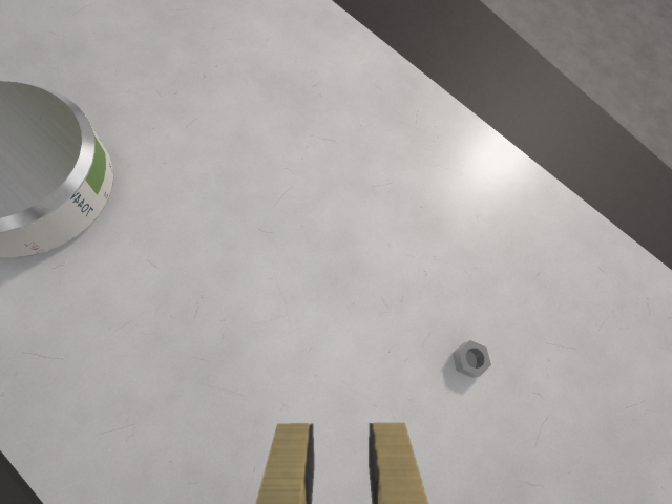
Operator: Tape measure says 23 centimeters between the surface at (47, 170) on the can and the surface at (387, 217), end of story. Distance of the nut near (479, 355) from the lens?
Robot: The depth is 28.4 centimeters.
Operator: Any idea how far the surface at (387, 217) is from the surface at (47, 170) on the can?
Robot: Straight line: 23 centimeters.
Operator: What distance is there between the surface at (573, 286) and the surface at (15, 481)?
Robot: I get 39.6 centimeters.
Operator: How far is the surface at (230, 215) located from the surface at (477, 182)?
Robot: I get 21 centimeters.
